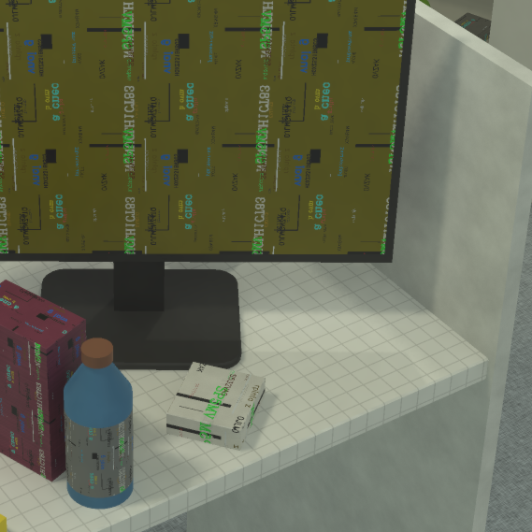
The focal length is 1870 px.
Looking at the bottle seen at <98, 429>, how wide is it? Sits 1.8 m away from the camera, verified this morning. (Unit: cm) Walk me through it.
Depth ≈ 180.0 cm (from the question)
Edge pixels: (65, 424), (132, 423)
Span in the image = √((132 − 65)² + (424 − 423)²) = 67 px
Real span = depth × span in the image / focal length = 180.0 × 67 / 1870 = 6.4 cm
